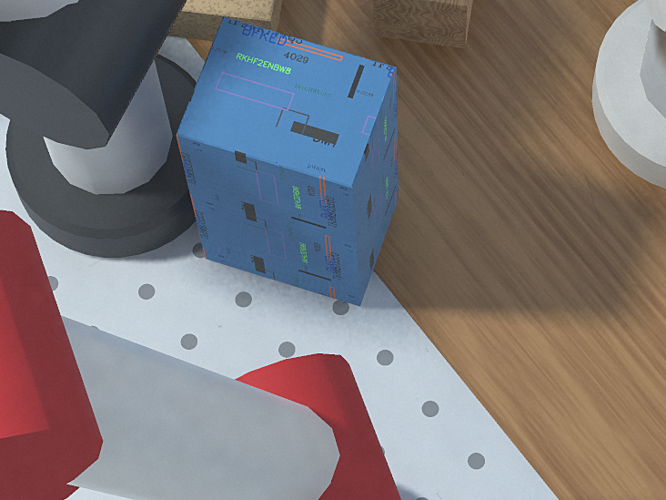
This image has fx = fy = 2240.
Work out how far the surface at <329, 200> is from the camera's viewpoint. Around 1058mm.
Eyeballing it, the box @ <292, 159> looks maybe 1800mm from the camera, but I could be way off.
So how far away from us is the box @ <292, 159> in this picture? Around 1040mm.
